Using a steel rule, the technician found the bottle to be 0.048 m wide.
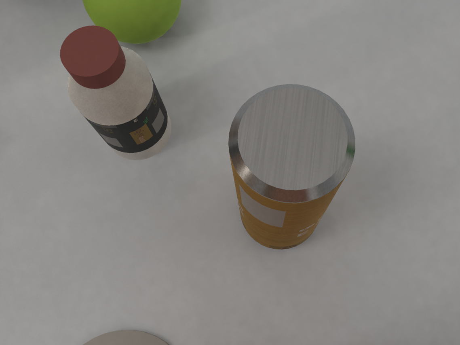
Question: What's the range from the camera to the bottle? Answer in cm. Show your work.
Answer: Real span ≈ 4.8 cm, as given
Edge pixels: (85, 118), (146, 65)
Span in the image = √((146 − 85)² + (118 − 65)²) = 81 px
Focal length ≈ 470 px
Depth = focal length × real span ÷ span in the image = 470 × 4.8 ÷ 81 = 27.9 cm
